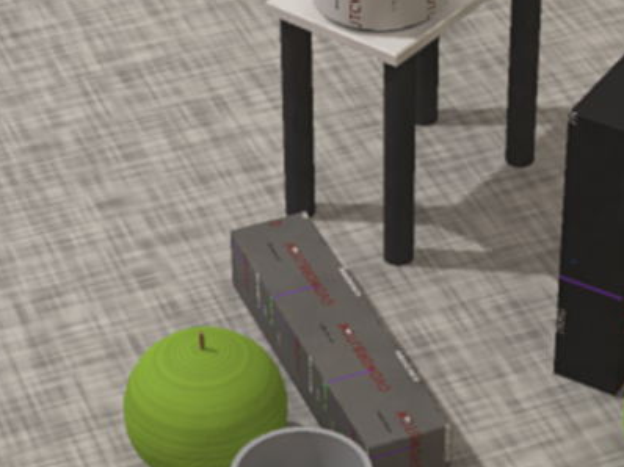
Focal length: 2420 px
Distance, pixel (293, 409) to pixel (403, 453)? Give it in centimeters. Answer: 9.2 centimeters
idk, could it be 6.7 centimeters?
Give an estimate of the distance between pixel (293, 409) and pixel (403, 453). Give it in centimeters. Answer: 9.2 centimeters
